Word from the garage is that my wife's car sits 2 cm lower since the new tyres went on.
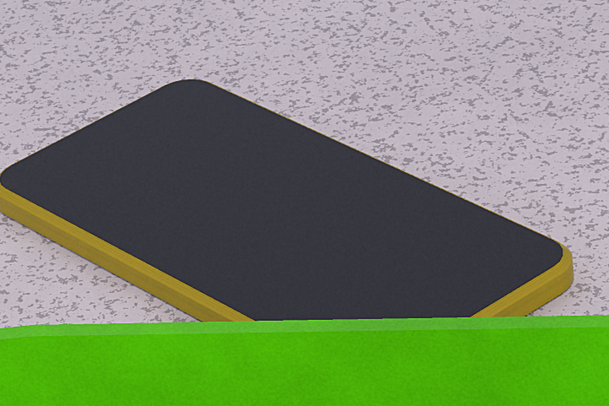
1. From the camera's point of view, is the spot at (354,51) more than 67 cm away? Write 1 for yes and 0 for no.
1
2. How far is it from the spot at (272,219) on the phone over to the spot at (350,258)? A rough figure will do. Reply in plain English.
Just about 3 cm.
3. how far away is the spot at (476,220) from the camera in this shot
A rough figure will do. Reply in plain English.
Close to 75 cm.
